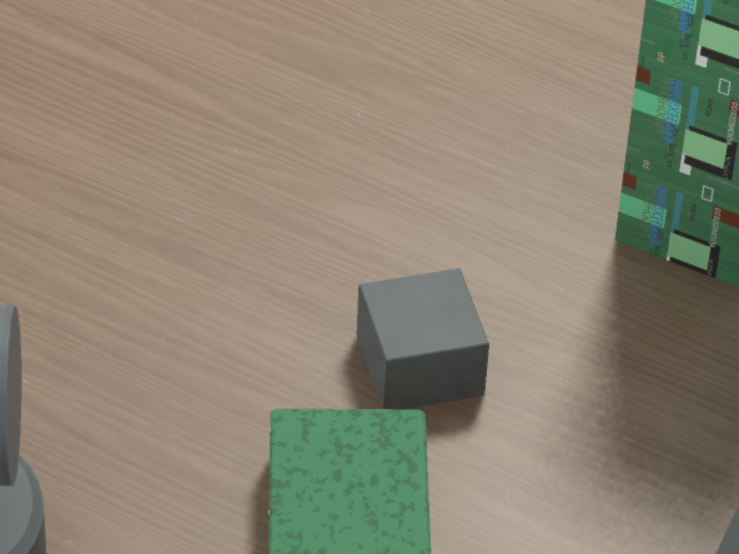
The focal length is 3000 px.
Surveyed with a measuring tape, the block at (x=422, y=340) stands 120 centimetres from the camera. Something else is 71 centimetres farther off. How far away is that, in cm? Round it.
191 centimetres
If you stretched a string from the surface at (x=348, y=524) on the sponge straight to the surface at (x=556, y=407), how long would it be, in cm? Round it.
roughly 12 centimetres
